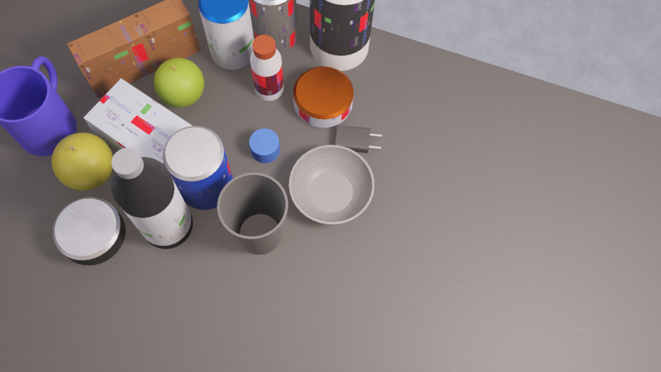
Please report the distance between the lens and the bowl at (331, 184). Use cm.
89.4
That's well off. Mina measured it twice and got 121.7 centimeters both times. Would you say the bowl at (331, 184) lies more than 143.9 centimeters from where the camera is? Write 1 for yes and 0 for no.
0
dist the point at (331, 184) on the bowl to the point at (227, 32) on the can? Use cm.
33.6
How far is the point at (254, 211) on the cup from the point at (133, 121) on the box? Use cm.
26.7
